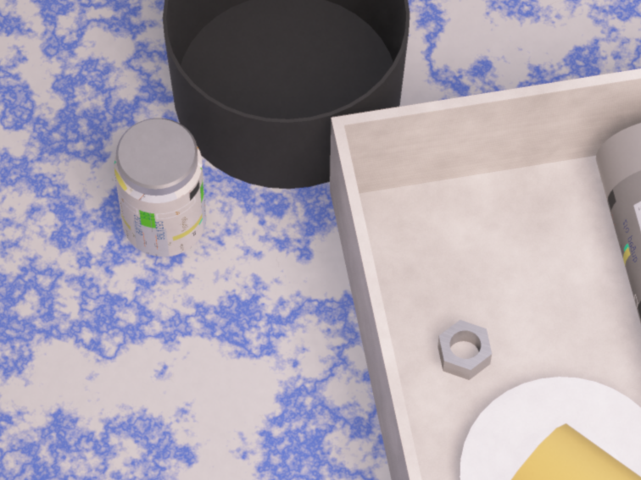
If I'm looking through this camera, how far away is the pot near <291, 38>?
About 1.99 m.
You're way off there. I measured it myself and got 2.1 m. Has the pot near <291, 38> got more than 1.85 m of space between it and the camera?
Yes.
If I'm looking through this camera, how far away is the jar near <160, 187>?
About 1.89 m.
